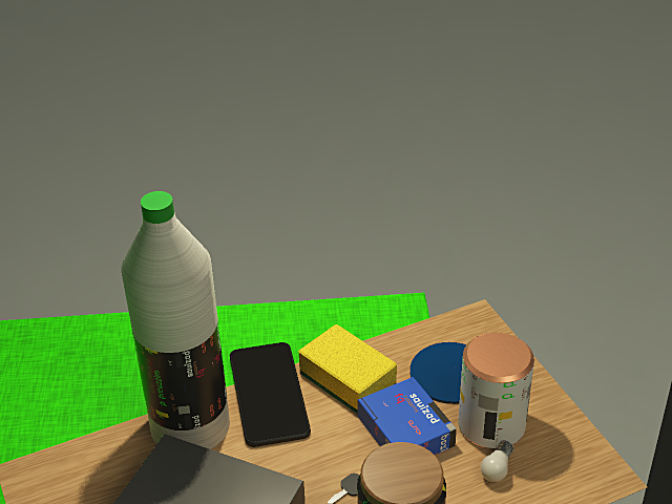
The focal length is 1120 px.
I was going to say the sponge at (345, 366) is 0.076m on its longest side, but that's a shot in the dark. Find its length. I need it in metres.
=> 0.099
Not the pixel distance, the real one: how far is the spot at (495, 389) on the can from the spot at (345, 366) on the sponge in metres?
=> 0.188
